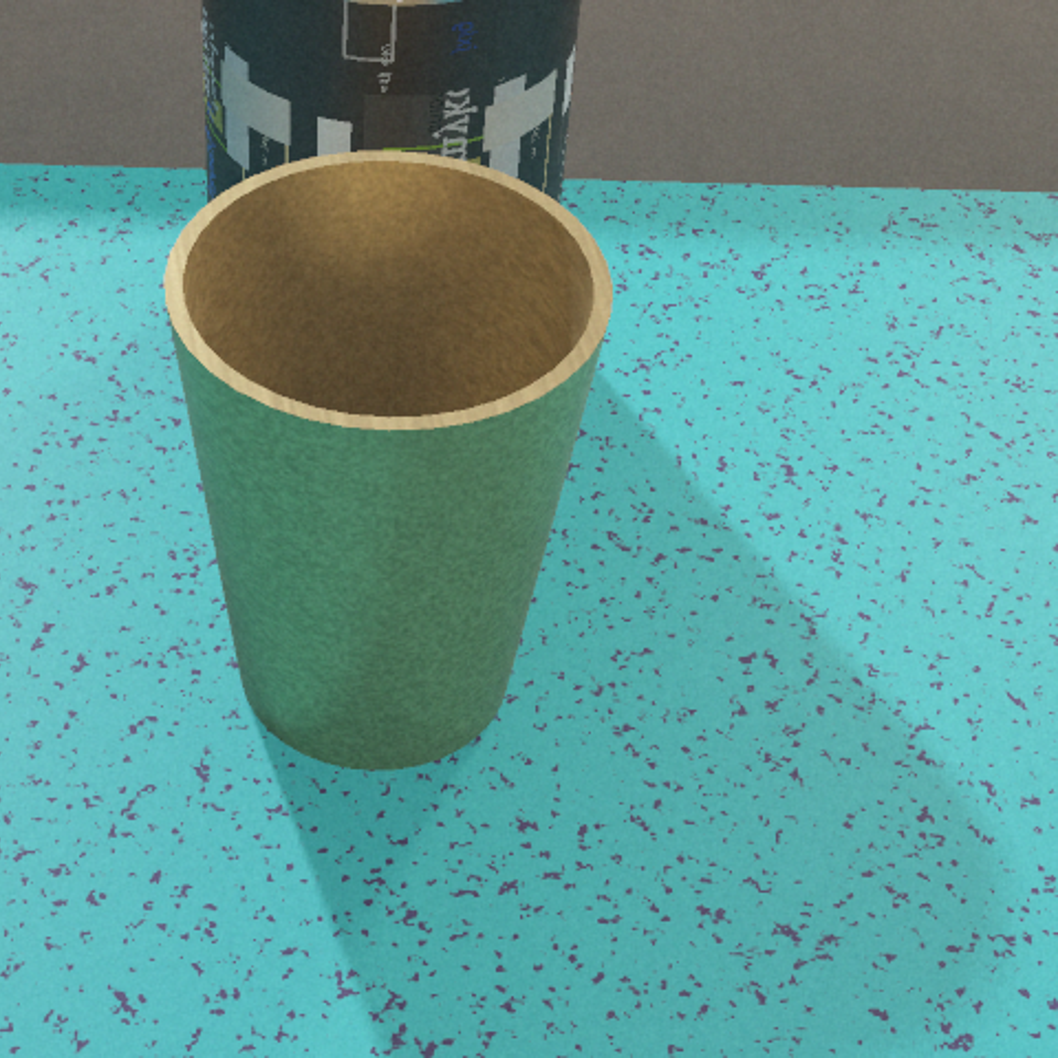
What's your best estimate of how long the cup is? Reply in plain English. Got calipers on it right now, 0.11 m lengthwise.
The span of the cup along its longest direction is 0.11 m.
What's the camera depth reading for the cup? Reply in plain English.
Relative to the camera, the cup sits at a depth of 0.375 m.
